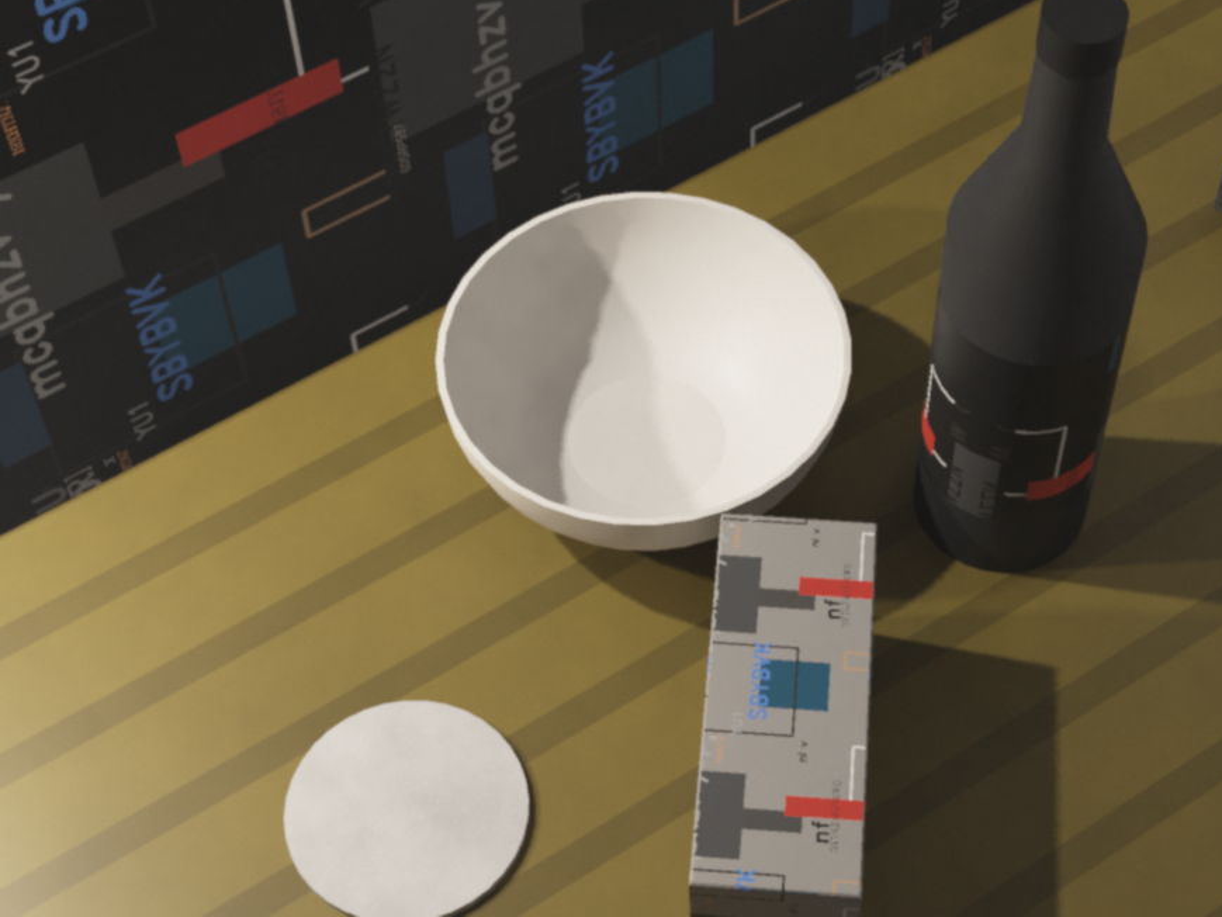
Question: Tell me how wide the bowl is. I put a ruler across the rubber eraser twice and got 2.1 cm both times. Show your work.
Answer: Distance from the camera ≈ 104.0 cm
Edge pixels: (438, 372), (850, 372)
Apparent size = 850 - 438 = 412 px
Focal length ≈ 2440 px
Actual size = distance from the camera × apparent size / focal length = 104.0 × 412 / 2440 = 17.6 cm
